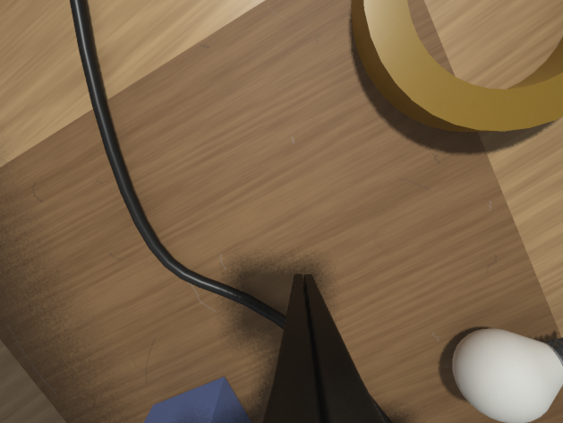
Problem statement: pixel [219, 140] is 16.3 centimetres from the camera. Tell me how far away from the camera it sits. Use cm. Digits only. 16.3
